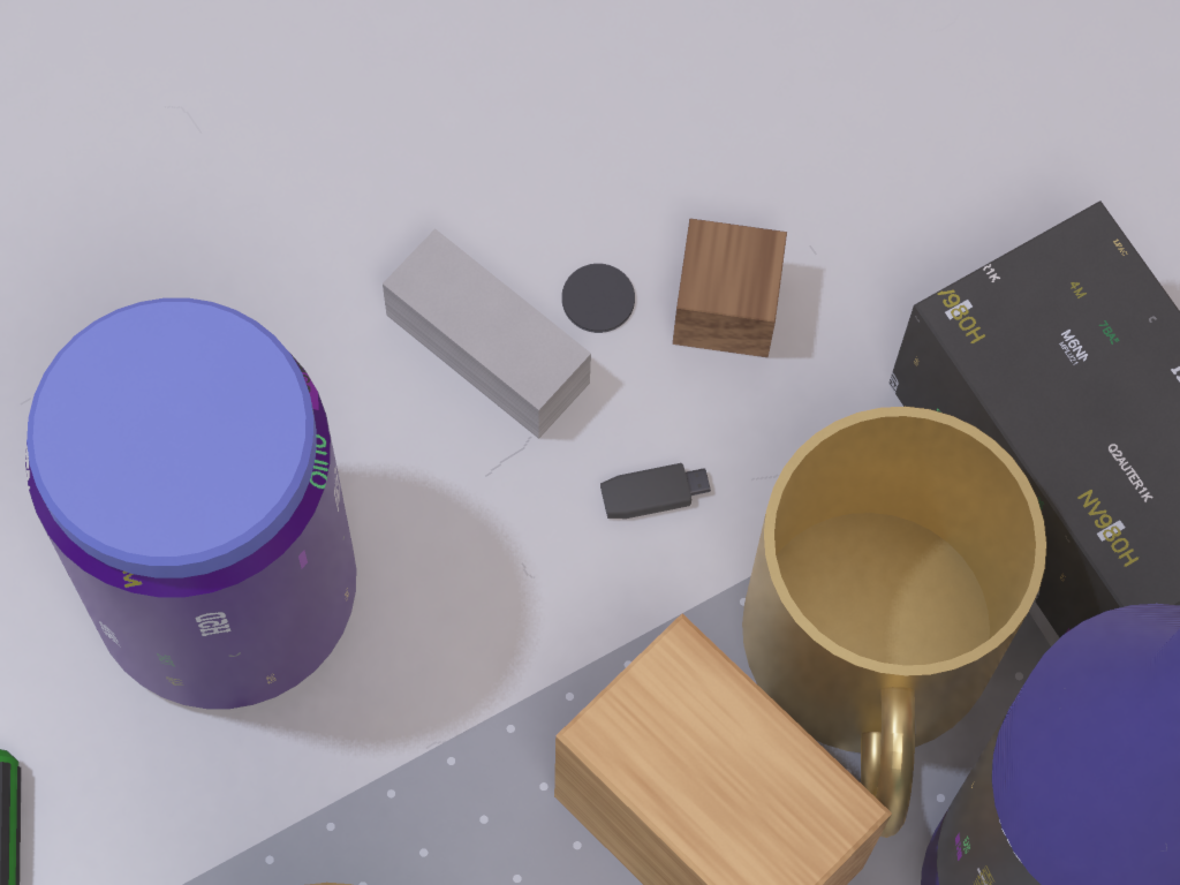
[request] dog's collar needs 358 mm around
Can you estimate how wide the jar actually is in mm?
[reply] 82
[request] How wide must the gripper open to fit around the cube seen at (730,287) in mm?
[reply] 32
